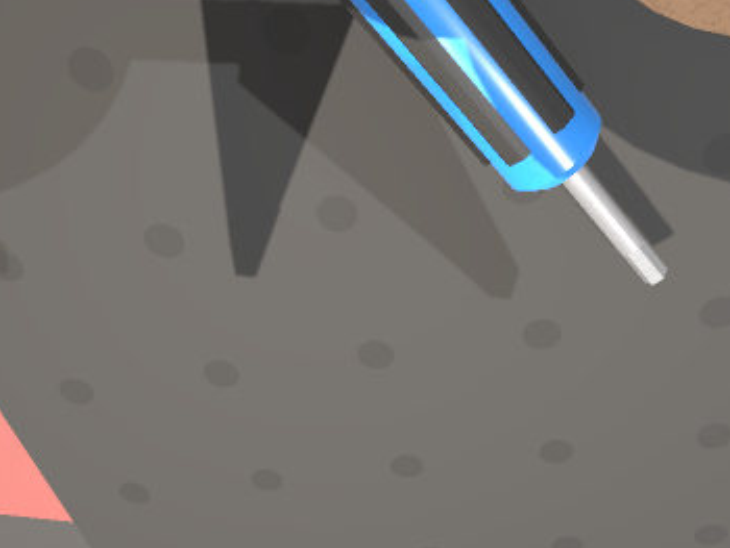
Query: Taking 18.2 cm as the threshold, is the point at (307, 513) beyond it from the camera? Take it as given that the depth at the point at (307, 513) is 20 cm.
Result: yes
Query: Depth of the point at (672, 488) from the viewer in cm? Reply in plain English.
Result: The point at (672, 488) sits 18.6 cm from the camera.
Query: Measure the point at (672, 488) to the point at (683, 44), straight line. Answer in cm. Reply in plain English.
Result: The straight-line distance between the point at (672, 488) and the point at (683, 44) is 10.1 cm.
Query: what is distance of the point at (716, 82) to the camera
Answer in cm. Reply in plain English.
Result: The camera is separated from the point at (716, 82) by 13.4 cm.
